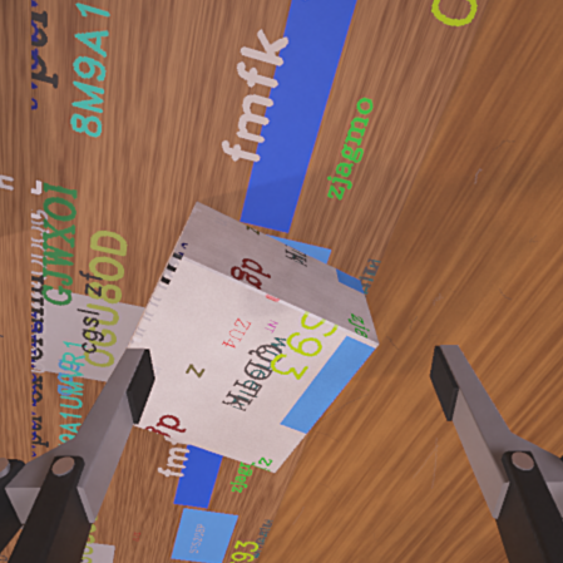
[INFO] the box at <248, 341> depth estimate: 17.4 cm.
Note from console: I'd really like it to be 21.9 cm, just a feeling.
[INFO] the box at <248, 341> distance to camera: 17.4 cm.
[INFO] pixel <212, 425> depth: 19.8 cm.
